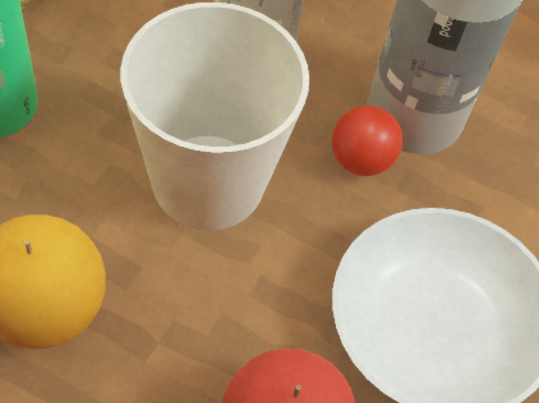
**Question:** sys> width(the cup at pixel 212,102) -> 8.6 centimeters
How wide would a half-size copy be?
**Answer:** 4.3 centimeters

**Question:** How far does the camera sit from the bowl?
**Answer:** 51.7 centimeters

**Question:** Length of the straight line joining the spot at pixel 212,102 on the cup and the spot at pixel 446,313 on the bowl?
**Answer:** 17.2 centimeters

